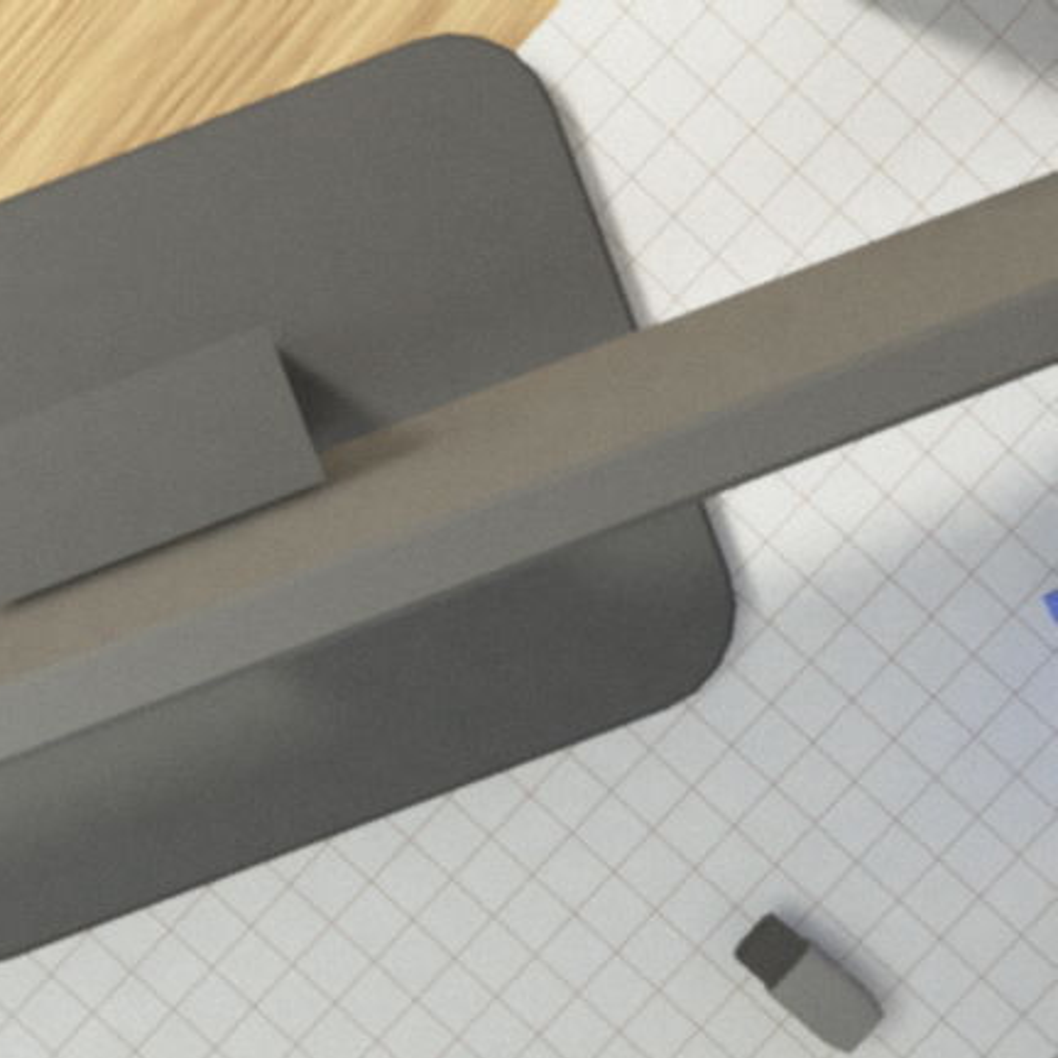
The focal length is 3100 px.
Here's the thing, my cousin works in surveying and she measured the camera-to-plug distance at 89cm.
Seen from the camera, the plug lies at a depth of 89cm.
